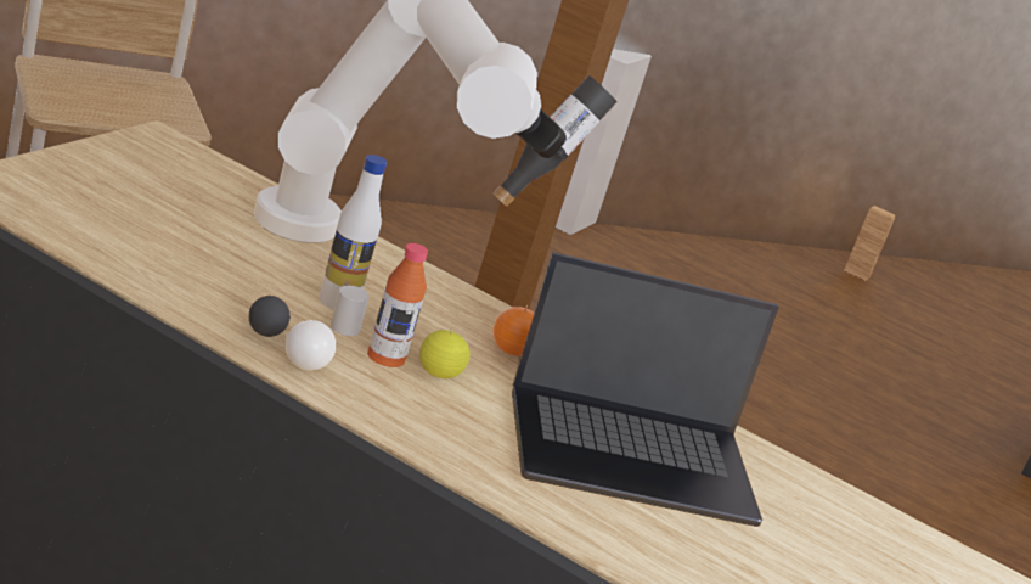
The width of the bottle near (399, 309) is 0.05 metres.
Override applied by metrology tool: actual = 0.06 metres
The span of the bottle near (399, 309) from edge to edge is 0.06 metres.
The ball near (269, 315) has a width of 0.06 metres.
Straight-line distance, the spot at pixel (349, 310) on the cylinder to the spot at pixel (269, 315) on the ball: 0.14 metres.
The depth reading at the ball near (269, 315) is 2.38 metres.
